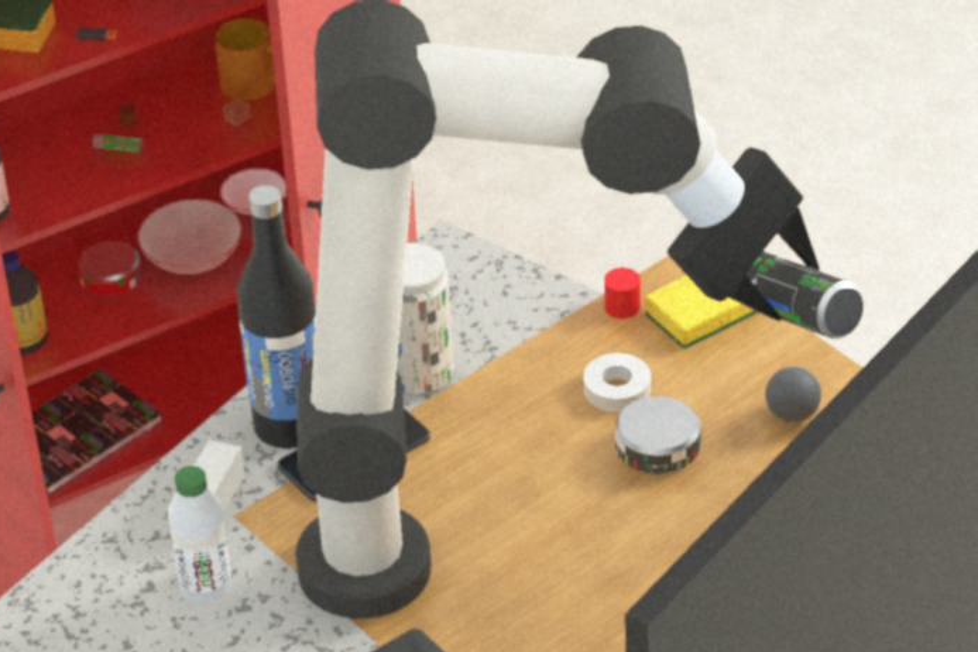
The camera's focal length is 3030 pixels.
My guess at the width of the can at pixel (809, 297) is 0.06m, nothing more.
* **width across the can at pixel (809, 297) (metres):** 0.05
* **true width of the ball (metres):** 0.05
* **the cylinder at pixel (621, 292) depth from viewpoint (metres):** 3.17
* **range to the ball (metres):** 3.02
